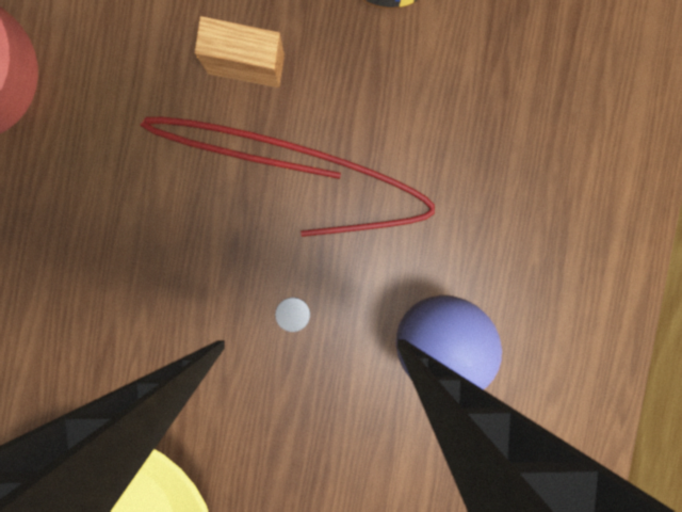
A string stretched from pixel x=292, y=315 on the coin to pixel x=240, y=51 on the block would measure 16 cm.
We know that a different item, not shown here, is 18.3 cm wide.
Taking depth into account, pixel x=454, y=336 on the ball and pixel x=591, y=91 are 20.2 cm apart.
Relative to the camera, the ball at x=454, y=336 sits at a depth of 15.1 cm.
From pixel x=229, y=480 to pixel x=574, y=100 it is 34.9 cm.
